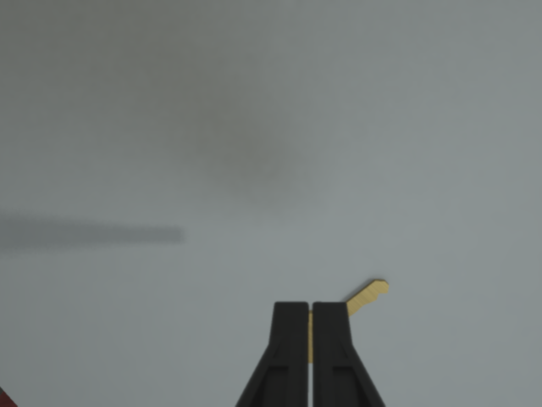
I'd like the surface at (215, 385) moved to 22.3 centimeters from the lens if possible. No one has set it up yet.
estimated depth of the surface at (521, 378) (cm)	20.3
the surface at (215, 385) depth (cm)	21.8
